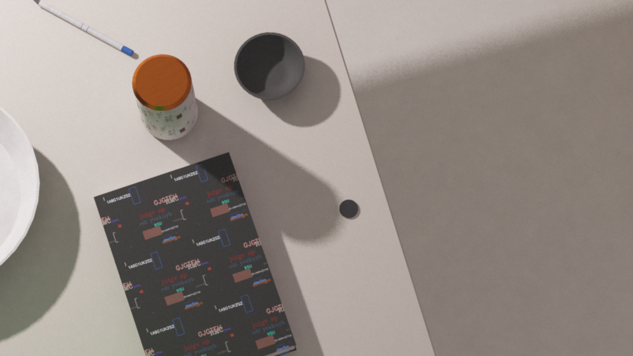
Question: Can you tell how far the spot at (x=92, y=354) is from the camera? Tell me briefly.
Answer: 2.38 metres from the camera.

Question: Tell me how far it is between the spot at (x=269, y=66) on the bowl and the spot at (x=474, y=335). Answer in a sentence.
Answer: The distance is about 0.89 metres.

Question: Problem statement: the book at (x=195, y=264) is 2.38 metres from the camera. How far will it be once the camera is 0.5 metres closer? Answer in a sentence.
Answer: It works out to 1.88 metres.

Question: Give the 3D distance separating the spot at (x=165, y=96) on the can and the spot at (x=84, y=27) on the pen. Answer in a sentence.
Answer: I get 0.2 metres.

